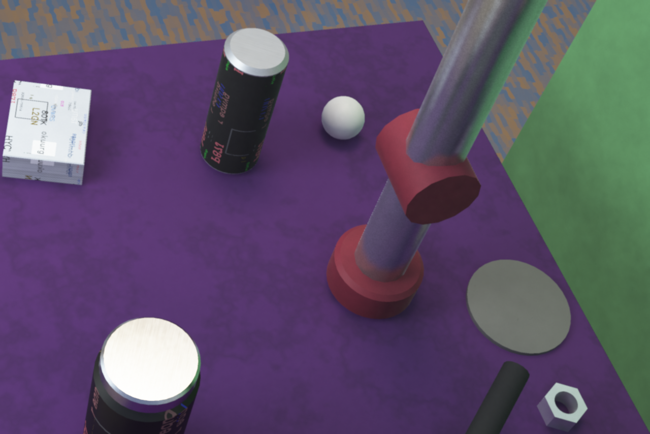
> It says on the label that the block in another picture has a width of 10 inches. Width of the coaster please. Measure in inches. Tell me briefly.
The width across the coaster works out to 3.7 inches.
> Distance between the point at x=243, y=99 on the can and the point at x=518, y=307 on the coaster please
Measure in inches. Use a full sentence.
In the real scene, the point at x=243, y=99 on the can and the point at x=518, y=307 on the coaster are separated by 11.7 inches, point to point.
